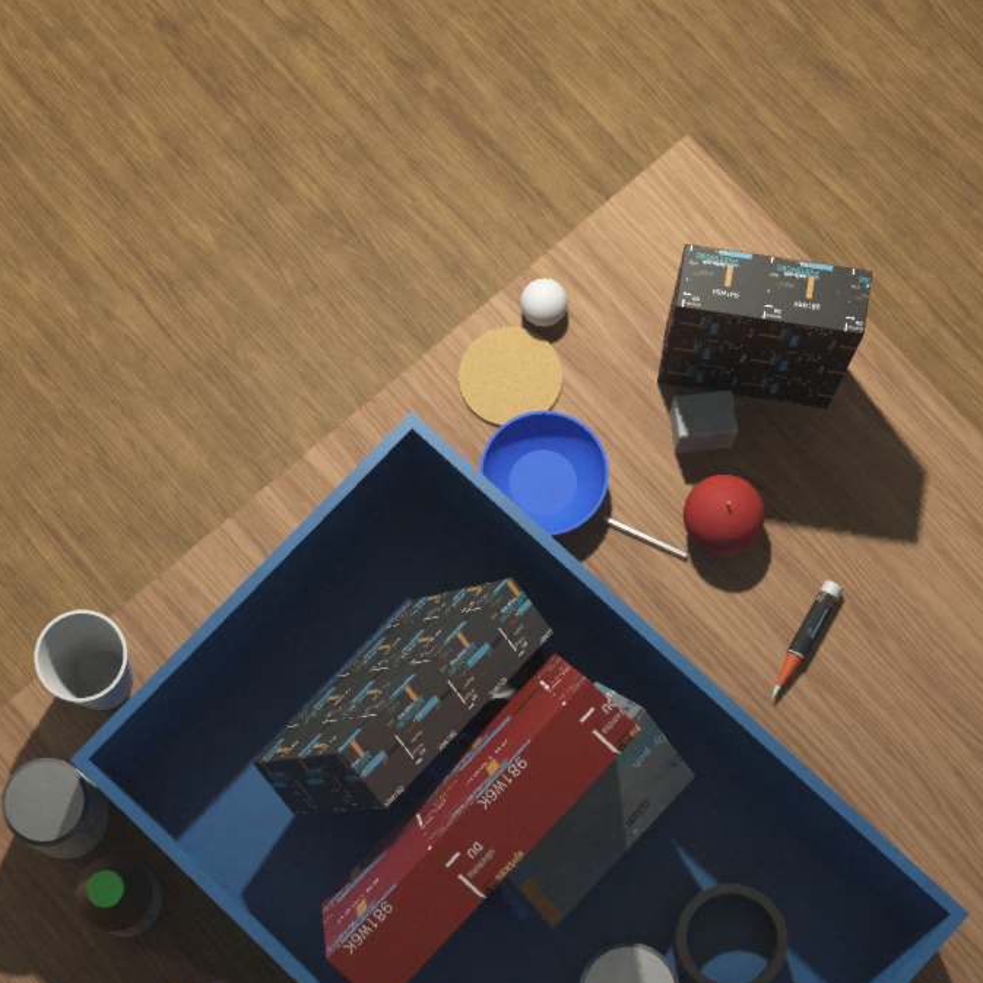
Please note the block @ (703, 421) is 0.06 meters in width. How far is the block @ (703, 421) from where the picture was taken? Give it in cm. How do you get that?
Physical size = 6.0 cm (as stated)
Edge pixels: (670, 424), (734, 418)
Size in the image = sqrt((734 - 670)^2 + (424 - 418)^2) = 64 px
Focal length: about 2290 px
Depth = focal length * physical size / size in the image = 2290 * 6.0 / 64 = 214.7 cm
